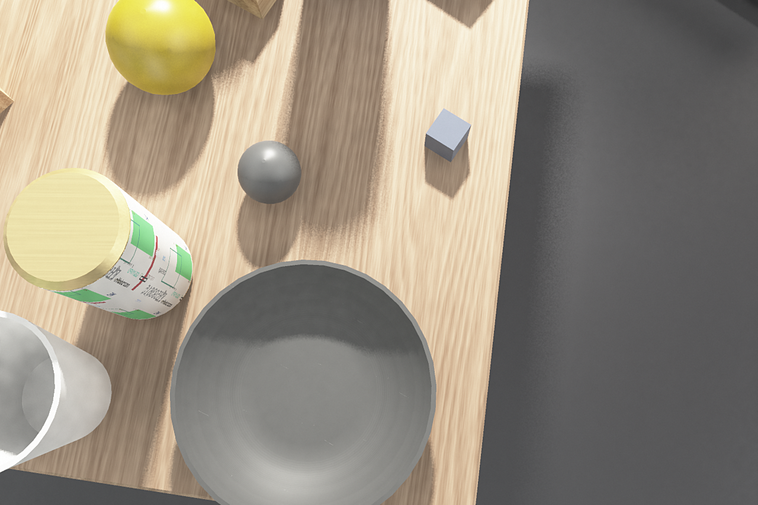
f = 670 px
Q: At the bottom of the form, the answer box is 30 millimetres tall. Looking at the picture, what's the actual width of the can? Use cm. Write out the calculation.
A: Distance ≈ 35.6 cm
Endpoints: (80, 301), (119, 188)
Size in pixels = √((119 − 80)² + (301 − 188)²) = 120 px
Physical size = distance × size in pixels / focal length = 35.6 × 120 / 670 = 6.4 cm
